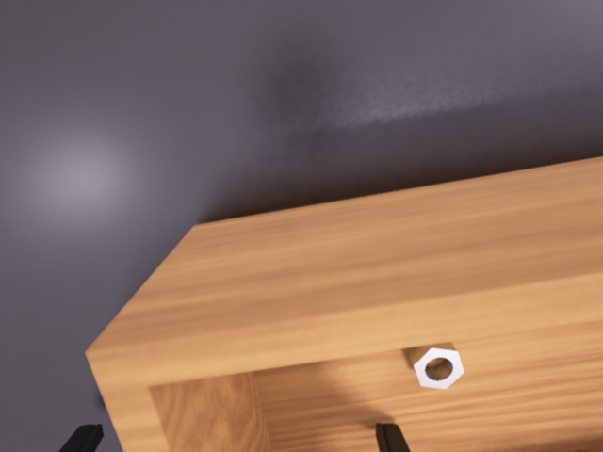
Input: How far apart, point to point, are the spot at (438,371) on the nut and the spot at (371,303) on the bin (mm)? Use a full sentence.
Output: Between the spot at (438,371) on the nut and the spot at (371,303) on the bin, the distance is 79 mm.
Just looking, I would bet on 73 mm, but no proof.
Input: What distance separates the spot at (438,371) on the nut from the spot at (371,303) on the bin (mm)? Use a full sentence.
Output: In the real scene, the spot at (438,371) on the nut and the spot at (371,303) on the bin are separated by 79 mm, point to point.
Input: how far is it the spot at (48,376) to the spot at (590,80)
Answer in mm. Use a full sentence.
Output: As the crow flies, the spot at (48,376) to the spot at (590,80) is 176 mm.
